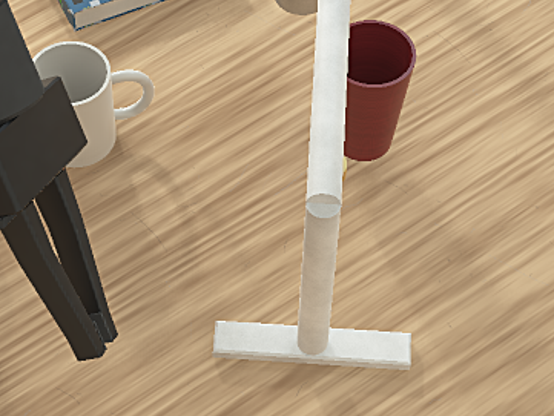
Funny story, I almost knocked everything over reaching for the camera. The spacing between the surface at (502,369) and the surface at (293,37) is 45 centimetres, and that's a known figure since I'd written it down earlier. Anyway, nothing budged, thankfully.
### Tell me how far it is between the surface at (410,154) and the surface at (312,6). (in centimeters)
It comes to 18.2 centimetres.

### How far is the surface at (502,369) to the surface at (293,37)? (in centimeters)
Straight line: 45 centimetres.

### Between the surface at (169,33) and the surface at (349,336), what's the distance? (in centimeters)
I get 42.8 centimetres.

